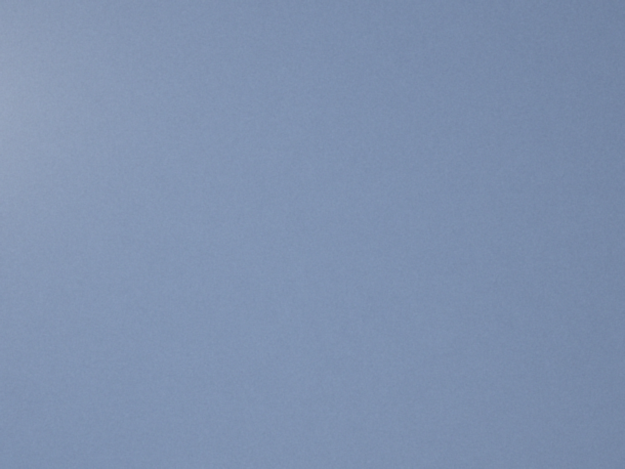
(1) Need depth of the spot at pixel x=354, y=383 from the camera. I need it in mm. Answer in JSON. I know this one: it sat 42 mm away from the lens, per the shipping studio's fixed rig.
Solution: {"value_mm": 42}
